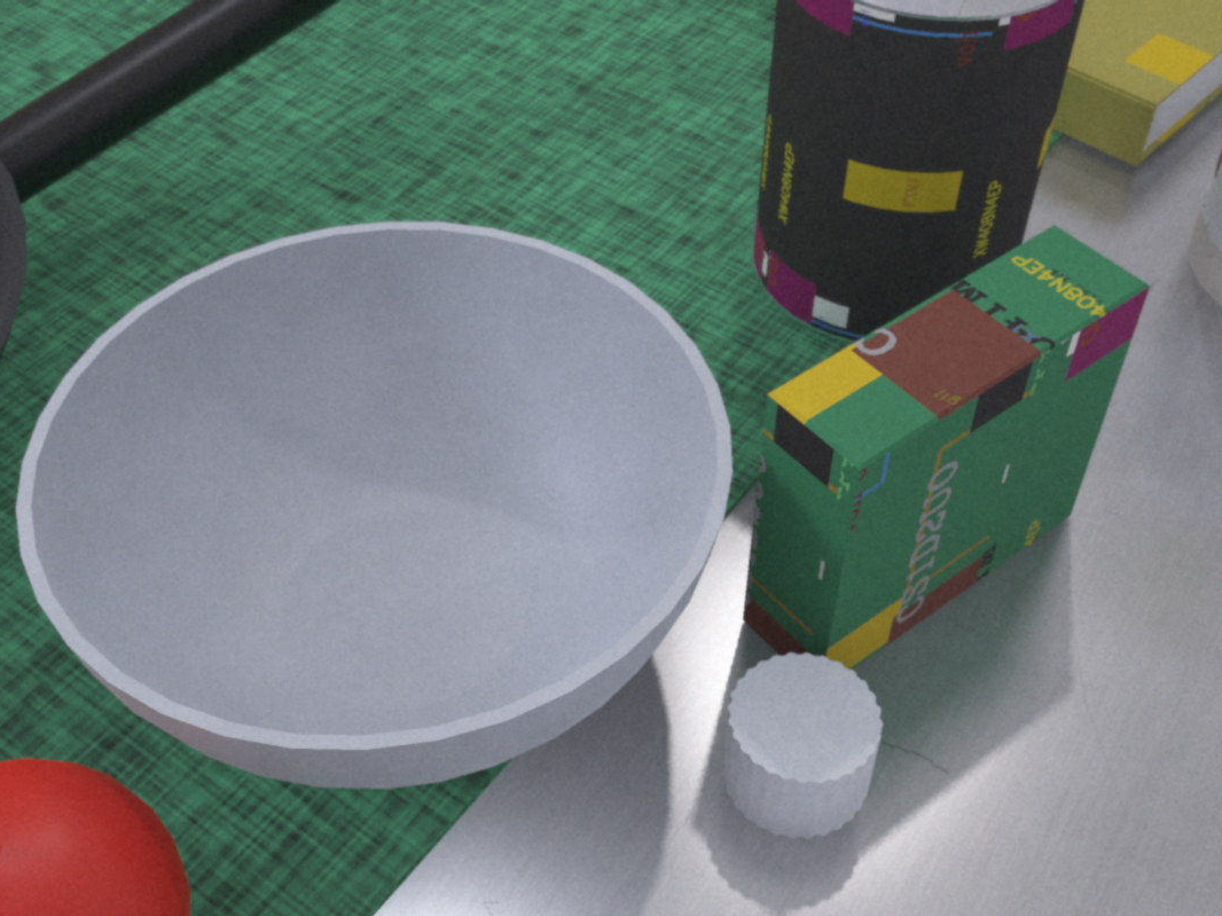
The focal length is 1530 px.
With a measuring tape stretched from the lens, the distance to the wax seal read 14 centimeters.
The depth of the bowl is 38.3 centimeters.
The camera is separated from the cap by 31.5 centimeters.
